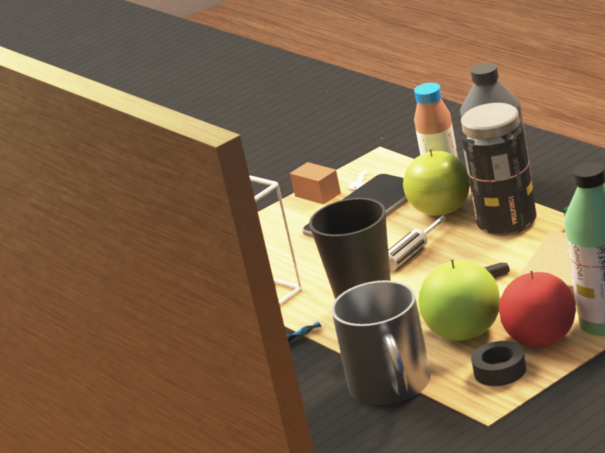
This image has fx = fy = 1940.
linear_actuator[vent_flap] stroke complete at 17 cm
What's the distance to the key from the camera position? about 234 cm
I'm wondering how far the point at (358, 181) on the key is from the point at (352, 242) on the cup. about 36 cm
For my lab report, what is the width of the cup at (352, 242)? about 7 cm
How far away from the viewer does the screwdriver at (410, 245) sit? about 215 cm
